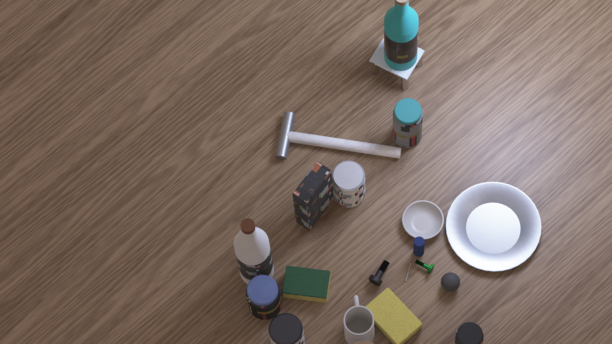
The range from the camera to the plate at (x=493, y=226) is 13.6 feet.
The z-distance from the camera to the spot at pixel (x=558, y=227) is 13.6 feet.
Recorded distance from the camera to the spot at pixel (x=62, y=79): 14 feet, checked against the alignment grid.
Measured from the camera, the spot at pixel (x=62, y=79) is 14 feet away.
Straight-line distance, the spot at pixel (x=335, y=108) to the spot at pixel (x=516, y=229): 1.6 feet.
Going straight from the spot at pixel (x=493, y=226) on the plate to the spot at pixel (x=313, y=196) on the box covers 1.4 feet.
